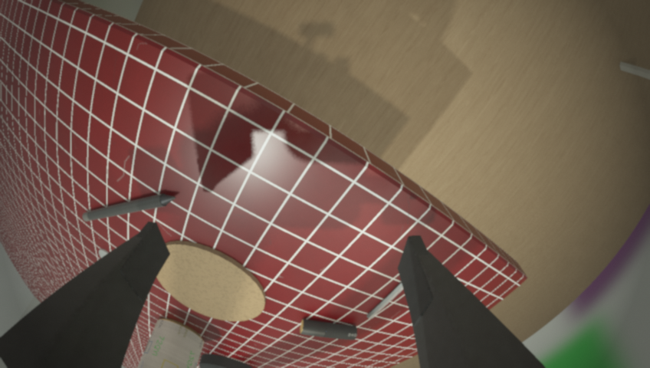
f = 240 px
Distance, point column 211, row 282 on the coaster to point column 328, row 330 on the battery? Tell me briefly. Roughly 0.106 meters.
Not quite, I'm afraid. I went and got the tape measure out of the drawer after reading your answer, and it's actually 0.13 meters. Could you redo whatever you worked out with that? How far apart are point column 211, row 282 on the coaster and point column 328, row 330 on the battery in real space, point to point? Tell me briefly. It comes to 0.13 meters.
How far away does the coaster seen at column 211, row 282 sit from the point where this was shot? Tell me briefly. That's 0.199 meters.
